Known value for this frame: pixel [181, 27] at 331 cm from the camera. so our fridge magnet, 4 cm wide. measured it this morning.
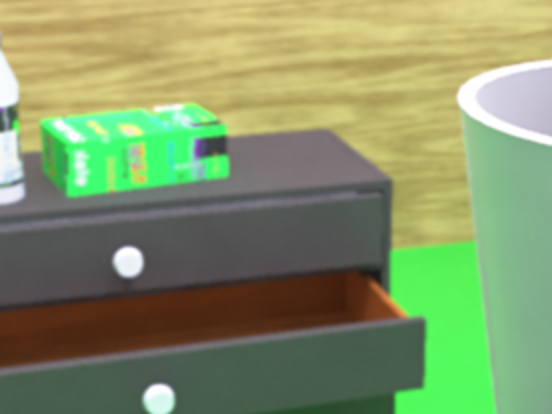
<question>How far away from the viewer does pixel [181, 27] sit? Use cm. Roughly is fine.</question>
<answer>331 cm</answer>
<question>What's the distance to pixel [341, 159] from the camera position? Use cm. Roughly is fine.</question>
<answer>Around 218 cm</answer>
